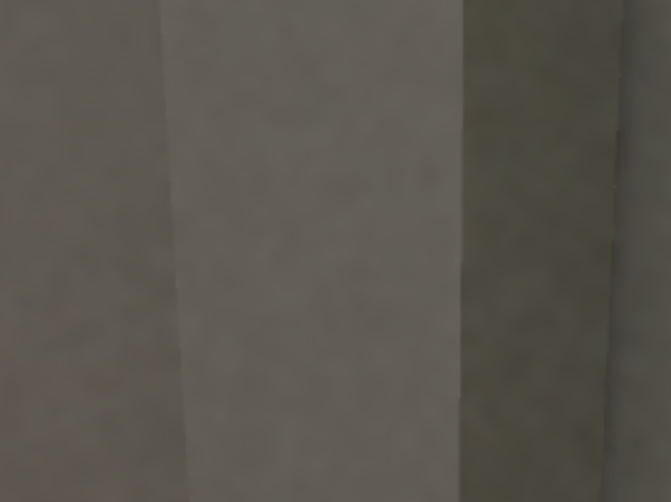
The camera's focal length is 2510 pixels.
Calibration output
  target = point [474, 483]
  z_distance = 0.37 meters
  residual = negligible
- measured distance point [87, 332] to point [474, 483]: 0.156 meters
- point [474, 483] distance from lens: 0.37 meters
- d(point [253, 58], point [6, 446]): 0.206 meters
